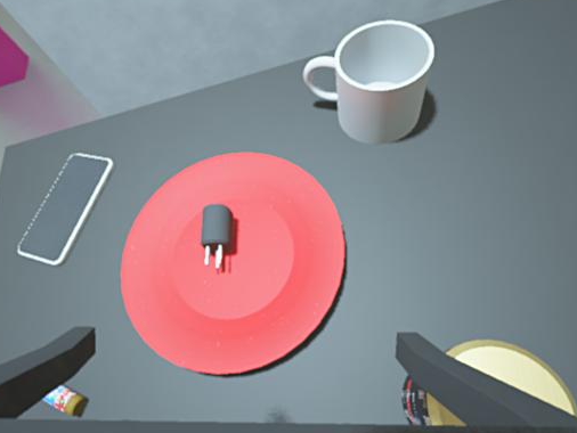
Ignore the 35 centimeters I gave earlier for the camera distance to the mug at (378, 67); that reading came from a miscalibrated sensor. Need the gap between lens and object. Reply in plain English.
Maybe 41.4 centimeters.
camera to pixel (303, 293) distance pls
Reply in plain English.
33.4 centimeters or so.
